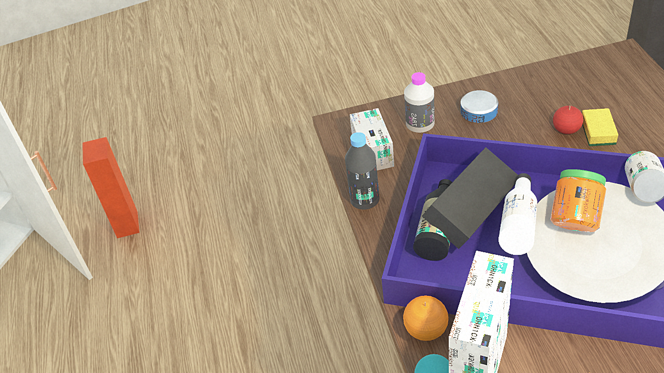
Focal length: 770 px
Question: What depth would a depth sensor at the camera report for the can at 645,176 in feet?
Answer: Its depth is about 4.6 feet.

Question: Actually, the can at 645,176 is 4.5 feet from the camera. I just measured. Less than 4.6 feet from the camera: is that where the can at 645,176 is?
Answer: yes

